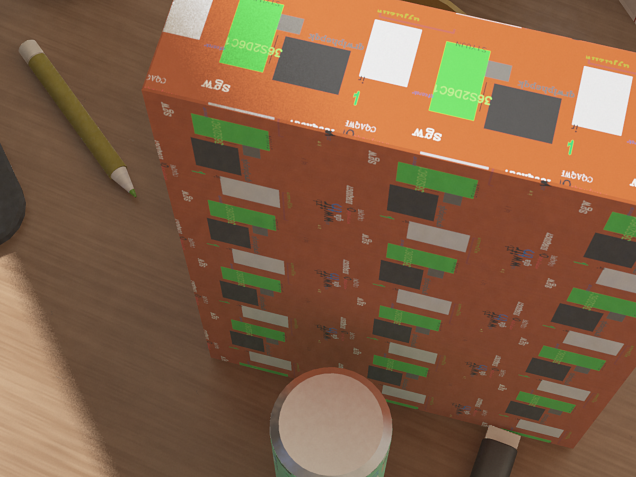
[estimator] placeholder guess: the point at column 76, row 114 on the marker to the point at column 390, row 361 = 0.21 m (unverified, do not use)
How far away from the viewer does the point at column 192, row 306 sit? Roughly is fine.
0.73 m.
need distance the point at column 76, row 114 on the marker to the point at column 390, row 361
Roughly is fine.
0.25 m.
